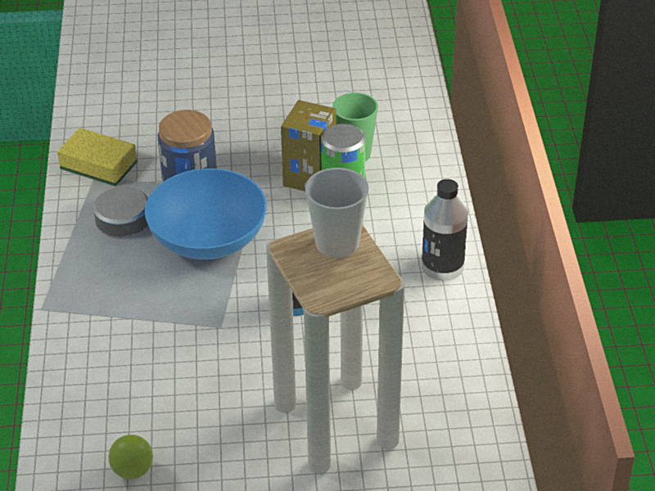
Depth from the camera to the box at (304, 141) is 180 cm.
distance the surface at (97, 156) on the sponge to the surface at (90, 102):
16 cm
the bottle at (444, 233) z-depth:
168 cm
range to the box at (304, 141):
180 cm
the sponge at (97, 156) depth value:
186 cm
